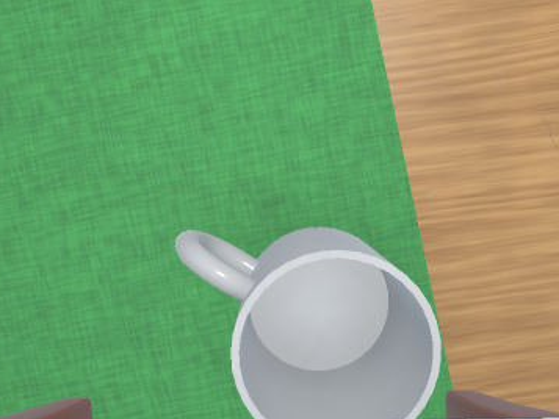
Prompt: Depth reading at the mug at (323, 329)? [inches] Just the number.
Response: 11.8

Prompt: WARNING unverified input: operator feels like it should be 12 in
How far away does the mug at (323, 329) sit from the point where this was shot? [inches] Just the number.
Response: 11.8

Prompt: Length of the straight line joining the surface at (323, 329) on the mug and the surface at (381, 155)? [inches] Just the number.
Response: 3.7

